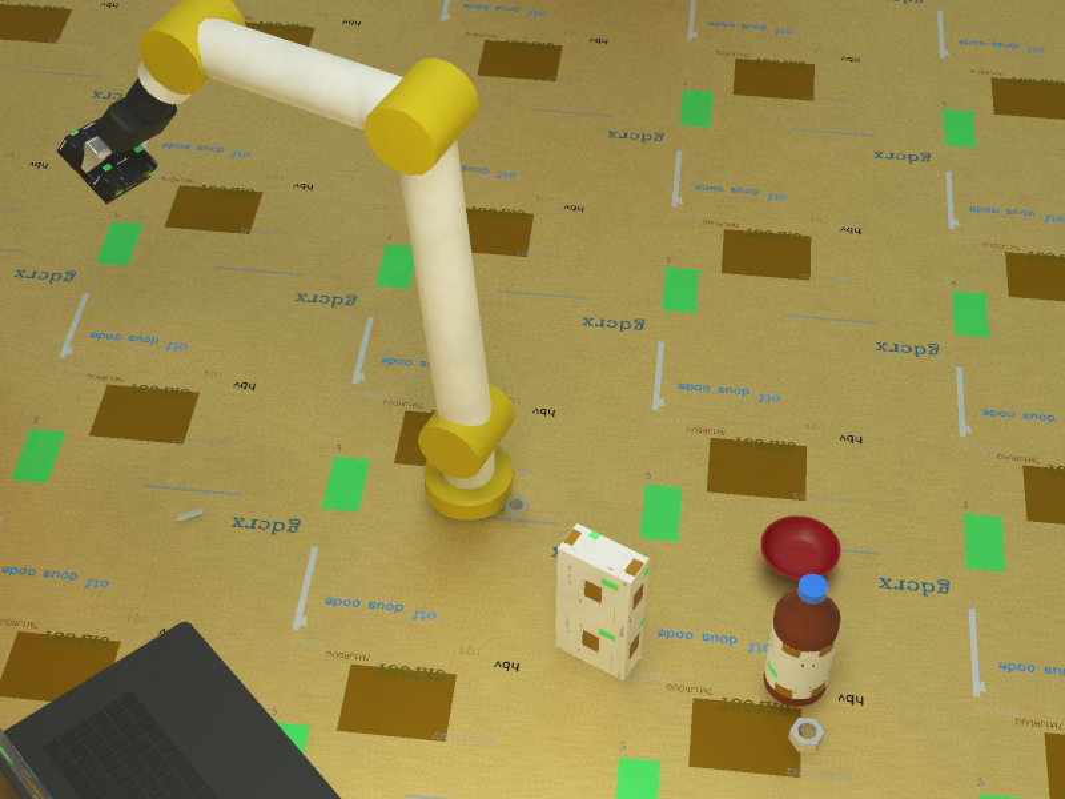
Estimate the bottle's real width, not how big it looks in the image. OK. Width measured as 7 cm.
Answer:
7 cm
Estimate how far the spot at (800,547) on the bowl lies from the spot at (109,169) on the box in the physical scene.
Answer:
about 95 cm
